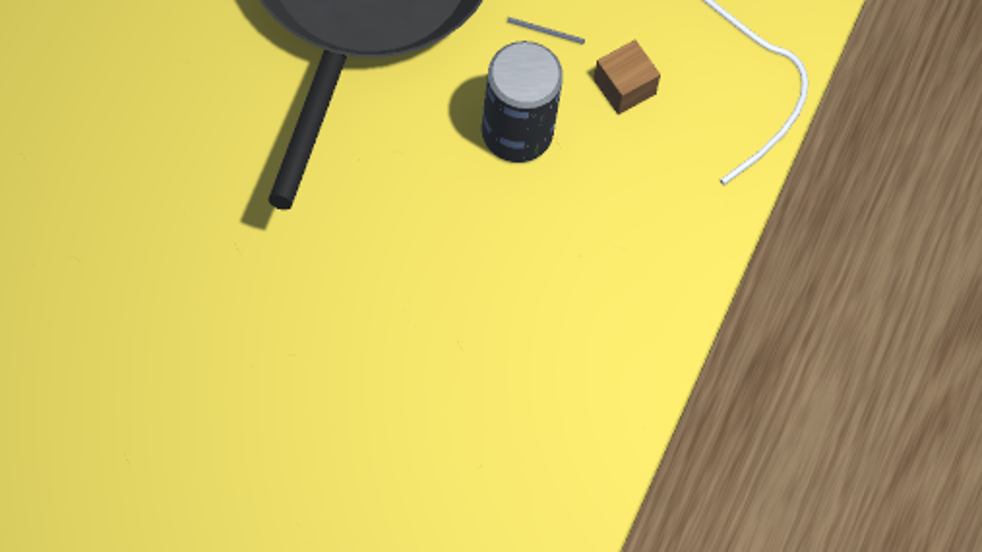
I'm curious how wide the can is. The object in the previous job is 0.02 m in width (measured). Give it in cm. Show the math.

Depth ≈ 256.8 cm
Edges: (484, 95), (556, 107)
Size in the image = √((556 - 484)² + (107 - 95)²) = 73 px
Focal length ≈ 2930 px
Real size = depth · size in the image / focal length = 256.8 · 73 / 2930 = 6.4 cm
